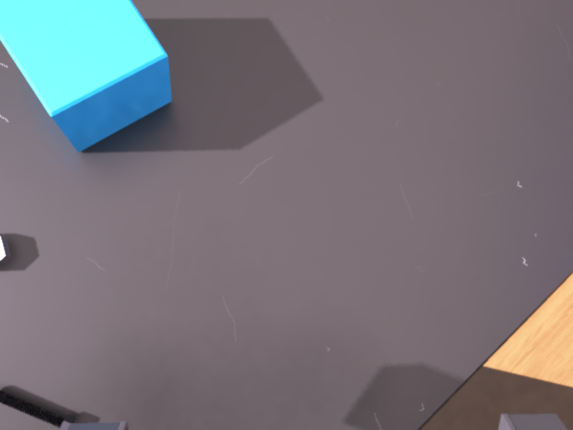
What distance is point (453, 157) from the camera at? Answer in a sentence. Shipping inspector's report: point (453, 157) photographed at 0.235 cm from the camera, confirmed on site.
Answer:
It looks closer to 0.235 m, so I'd double-check that 0.235 cm.
